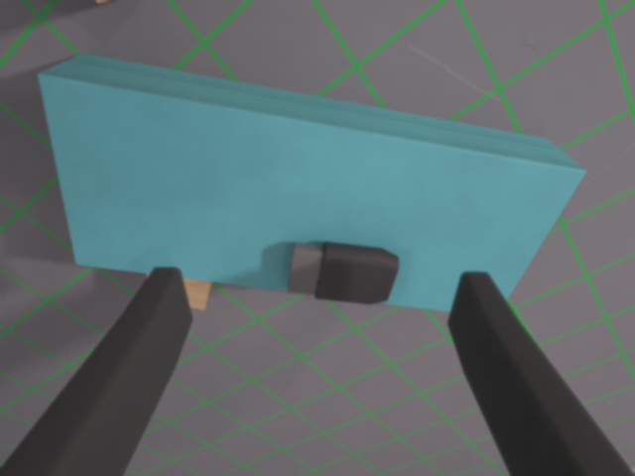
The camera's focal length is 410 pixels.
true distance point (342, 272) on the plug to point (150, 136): 7.6 cm.
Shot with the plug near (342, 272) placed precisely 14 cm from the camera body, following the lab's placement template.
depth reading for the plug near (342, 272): 14 cm.
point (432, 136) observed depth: 12.9 cm.
